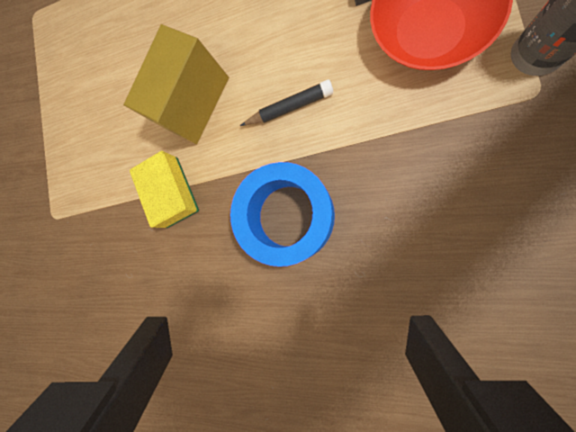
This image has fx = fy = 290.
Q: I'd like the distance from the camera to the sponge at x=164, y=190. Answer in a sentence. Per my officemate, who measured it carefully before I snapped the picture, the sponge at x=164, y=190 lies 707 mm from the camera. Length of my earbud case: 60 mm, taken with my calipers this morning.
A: The camera sees the sponge at x=164, y=190 at a depth of 707 mm.
